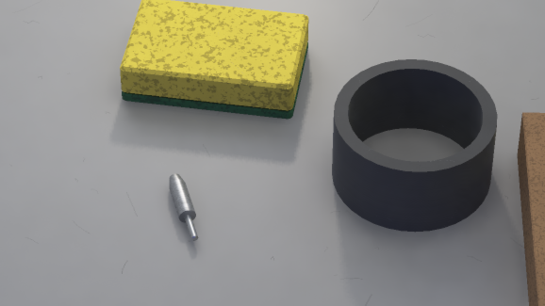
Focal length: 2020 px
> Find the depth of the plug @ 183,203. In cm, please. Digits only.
113.9
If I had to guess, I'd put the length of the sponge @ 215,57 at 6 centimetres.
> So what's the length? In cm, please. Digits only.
10.6
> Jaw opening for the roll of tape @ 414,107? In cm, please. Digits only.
8.9
